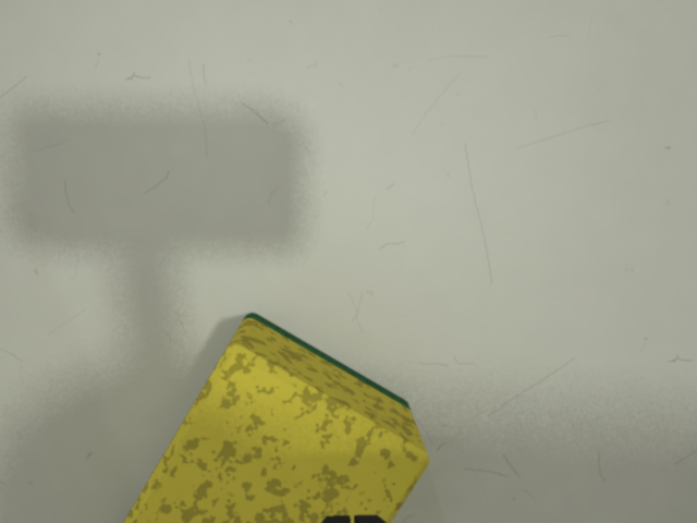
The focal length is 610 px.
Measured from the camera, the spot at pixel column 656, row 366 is 19.3 cm away.
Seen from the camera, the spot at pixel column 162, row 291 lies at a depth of 18.4 cm.
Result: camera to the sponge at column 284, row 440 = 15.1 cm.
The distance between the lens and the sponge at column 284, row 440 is 15.1 cm.
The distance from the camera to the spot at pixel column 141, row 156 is 17.9 cm.
